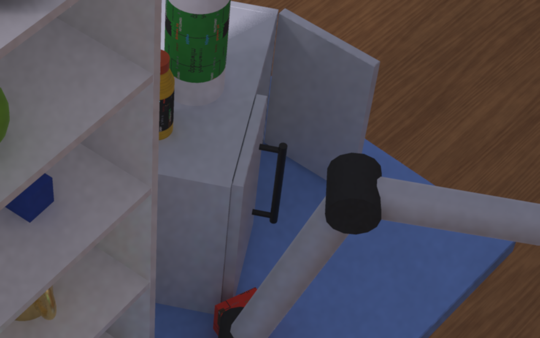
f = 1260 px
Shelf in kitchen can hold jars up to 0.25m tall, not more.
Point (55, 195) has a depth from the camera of 1.32m.
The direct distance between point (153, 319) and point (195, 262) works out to 0.1m.
